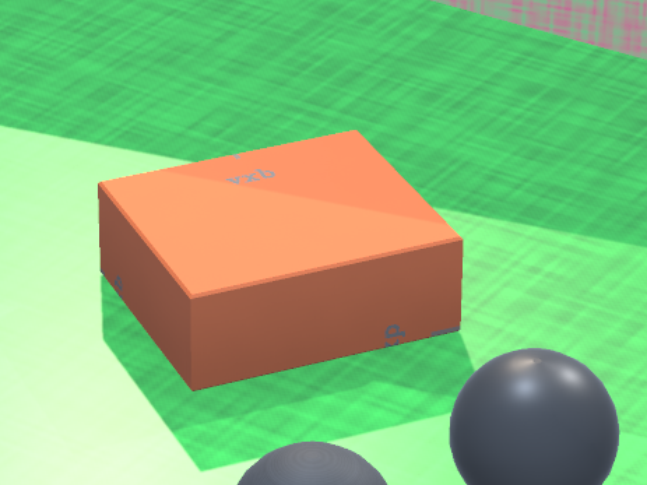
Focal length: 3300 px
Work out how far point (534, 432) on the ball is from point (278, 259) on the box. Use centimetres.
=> 11cm
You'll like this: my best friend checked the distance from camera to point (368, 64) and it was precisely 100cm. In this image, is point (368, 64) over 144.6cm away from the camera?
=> nope
